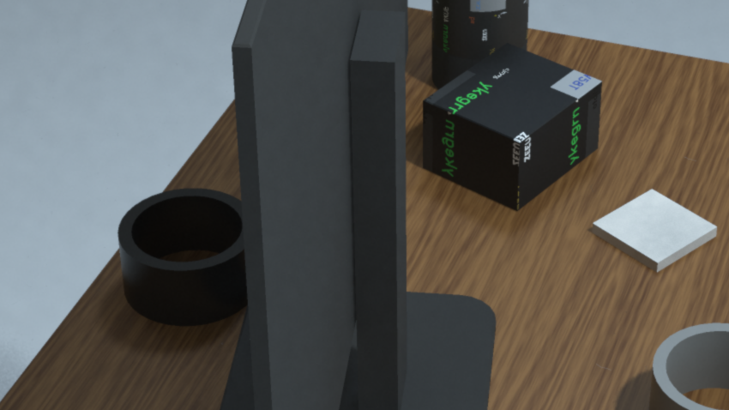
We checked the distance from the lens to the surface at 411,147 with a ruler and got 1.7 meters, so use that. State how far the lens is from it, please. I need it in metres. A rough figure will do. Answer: 1.7 meters
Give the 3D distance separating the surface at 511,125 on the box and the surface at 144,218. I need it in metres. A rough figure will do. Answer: 0.3 meters
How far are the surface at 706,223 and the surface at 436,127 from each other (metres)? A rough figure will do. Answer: 0.23 meters
